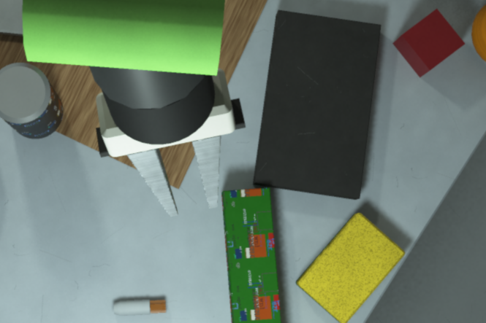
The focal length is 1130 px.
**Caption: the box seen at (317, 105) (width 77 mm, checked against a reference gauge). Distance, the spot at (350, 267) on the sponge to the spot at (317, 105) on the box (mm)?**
About 119 mm

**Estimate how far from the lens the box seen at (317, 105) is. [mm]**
About 823 mm

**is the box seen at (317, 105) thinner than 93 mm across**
Yes

